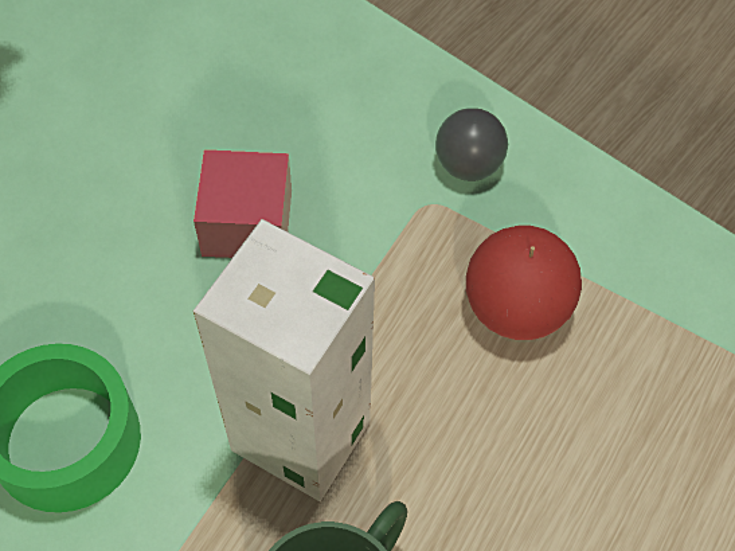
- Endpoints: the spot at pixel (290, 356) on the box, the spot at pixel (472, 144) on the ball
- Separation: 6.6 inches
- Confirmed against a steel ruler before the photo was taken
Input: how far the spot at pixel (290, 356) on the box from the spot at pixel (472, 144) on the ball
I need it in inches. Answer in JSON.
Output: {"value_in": 6.6}
